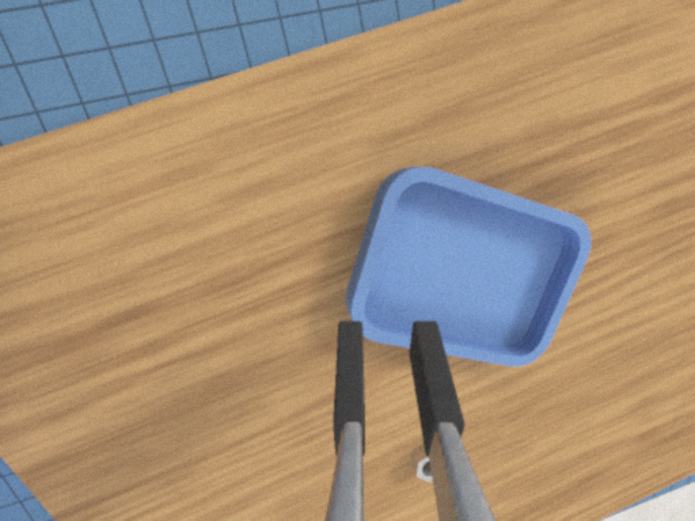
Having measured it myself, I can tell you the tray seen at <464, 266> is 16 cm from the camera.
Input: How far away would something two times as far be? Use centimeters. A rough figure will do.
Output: 32
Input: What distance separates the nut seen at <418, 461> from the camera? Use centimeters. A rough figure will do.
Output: 18
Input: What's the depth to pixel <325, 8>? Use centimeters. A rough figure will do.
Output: 13
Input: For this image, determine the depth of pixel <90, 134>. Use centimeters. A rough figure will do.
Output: 12
